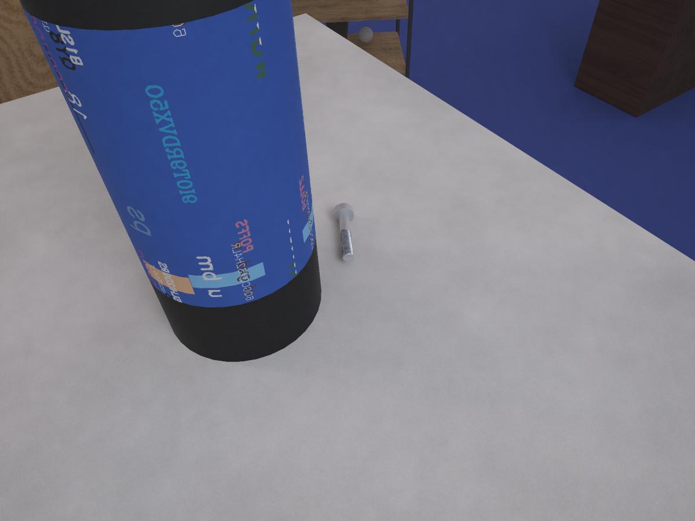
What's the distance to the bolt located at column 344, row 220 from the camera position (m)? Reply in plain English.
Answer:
Estimated at 0.289 meters.
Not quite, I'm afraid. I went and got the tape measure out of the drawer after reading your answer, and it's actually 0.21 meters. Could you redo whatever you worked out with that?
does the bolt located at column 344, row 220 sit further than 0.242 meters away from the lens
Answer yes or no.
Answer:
no
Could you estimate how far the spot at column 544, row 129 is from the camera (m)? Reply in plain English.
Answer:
The depth is 1.312 meters.
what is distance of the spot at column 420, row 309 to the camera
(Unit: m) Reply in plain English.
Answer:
0.186 meters.
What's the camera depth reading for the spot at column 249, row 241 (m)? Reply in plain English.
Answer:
0.138 meters from the camera.
